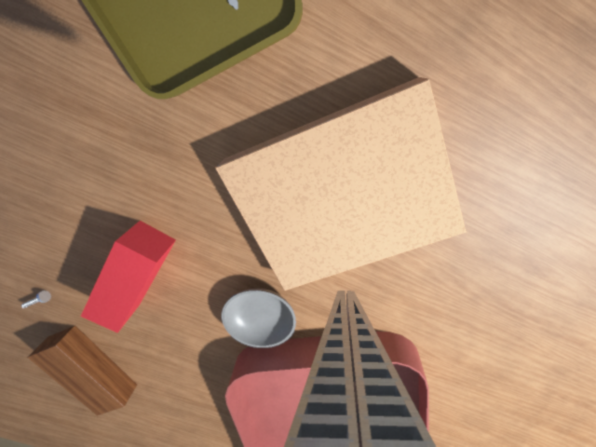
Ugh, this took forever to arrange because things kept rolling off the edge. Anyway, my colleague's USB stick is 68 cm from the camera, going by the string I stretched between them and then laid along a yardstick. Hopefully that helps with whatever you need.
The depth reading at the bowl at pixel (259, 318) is 43.2 cm.
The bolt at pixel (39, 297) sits 43.3 cm from the camera.
